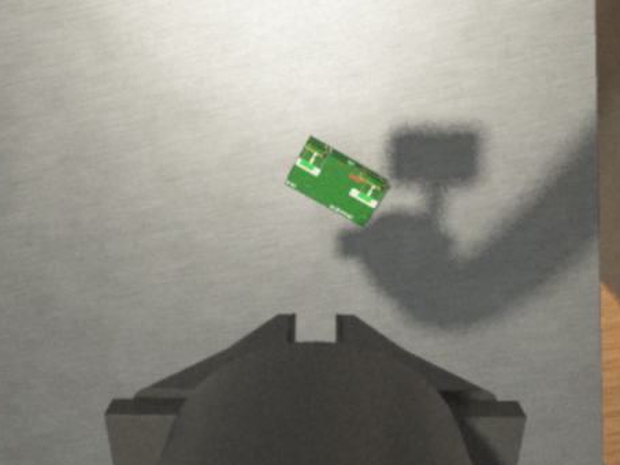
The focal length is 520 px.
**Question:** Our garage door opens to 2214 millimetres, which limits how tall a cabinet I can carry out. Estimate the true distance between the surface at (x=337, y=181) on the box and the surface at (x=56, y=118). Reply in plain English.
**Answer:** The vector from the surface at (x=337, y=181) on the box to the surface at (x=56, y=118) has a length of 257 millimetres.

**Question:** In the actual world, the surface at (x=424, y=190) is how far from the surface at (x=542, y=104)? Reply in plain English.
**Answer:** The vector from the surface at (x=424, y=190) to the surface at (x=542, y=104) has a length of 119 millimetres.

